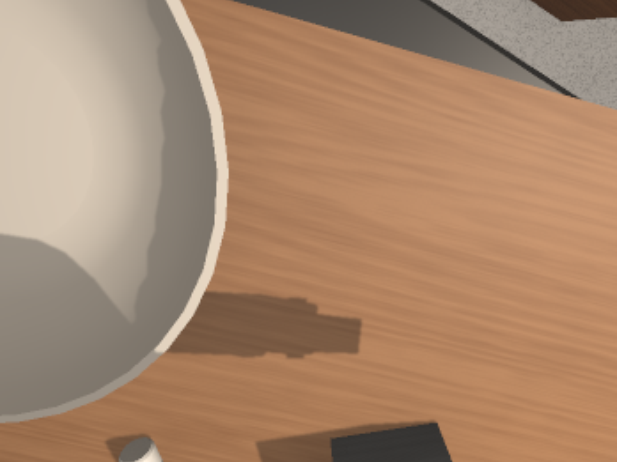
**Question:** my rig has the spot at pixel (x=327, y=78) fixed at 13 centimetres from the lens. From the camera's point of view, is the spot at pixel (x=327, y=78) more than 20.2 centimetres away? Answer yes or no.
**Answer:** no

